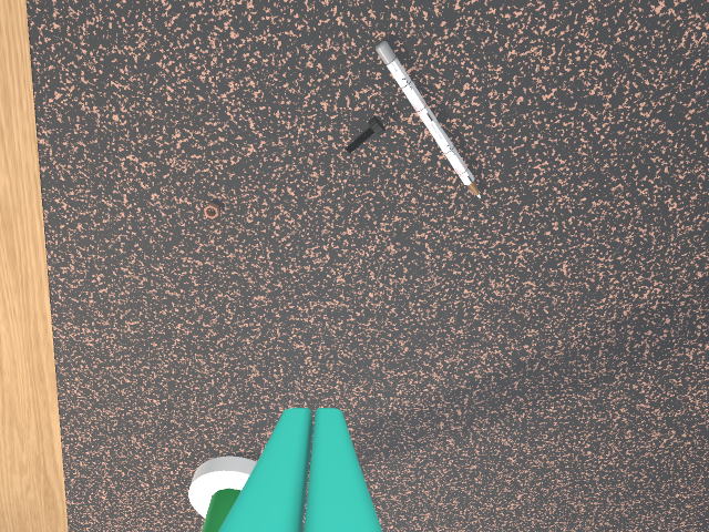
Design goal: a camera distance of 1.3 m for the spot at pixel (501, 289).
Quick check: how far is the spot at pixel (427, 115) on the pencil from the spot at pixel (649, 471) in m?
0.419 m

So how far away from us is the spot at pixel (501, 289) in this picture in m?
0.427 m

